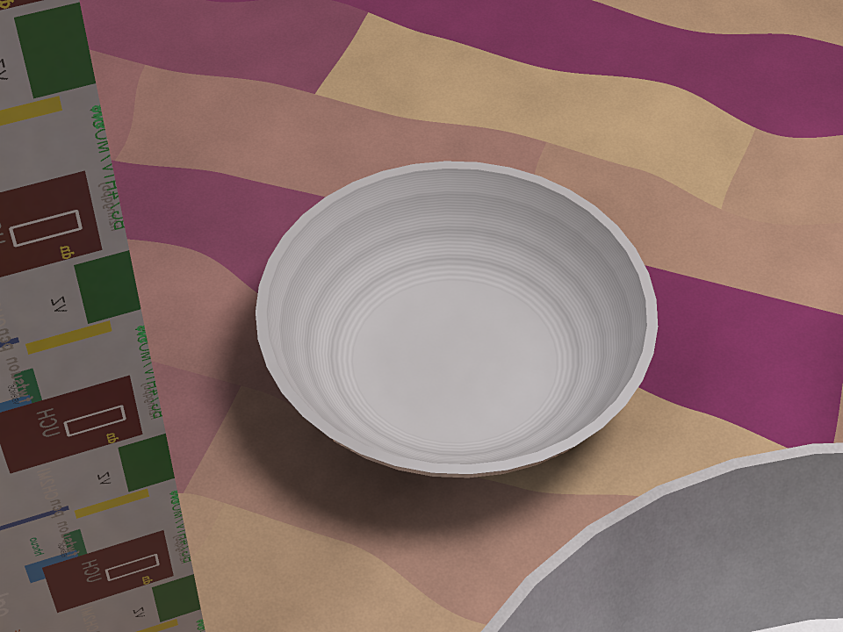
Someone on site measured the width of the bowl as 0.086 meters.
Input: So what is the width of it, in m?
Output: 0.086 meters
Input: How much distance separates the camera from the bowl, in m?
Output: 0.381 meters.
